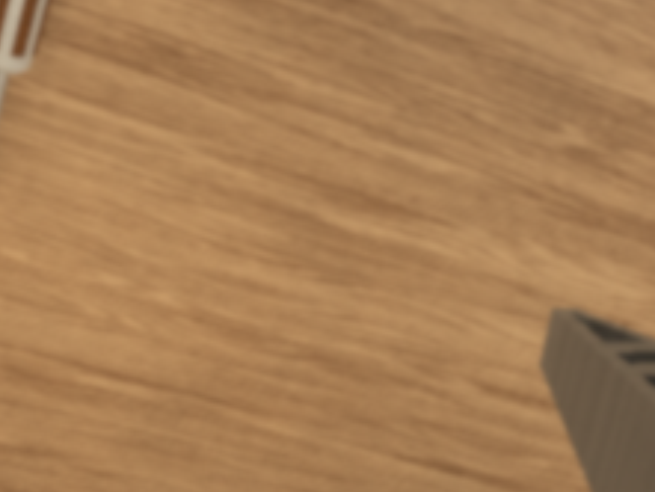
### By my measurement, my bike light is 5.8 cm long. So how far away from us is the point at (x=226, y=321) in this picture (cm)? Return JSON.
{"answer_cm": 41.9}

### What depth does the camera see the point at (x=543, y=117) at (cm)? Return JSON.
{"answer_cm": 37.8}

